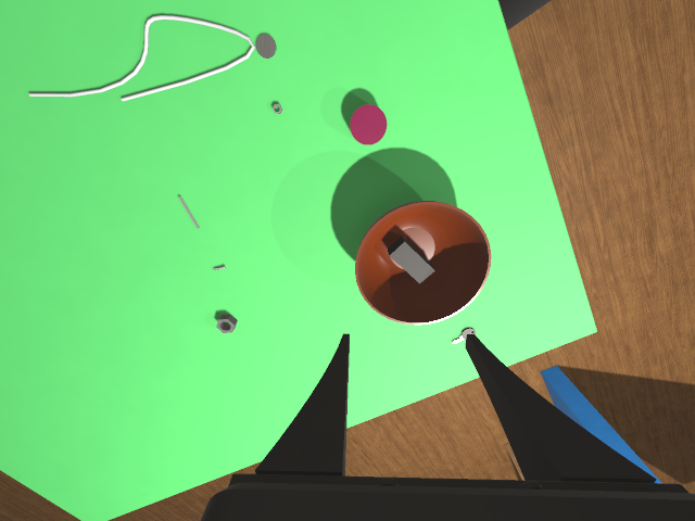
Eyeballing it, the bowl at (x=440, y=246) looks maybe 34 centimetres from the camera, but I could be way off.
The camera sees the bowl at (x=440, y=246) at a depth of 40.4 centimetres.
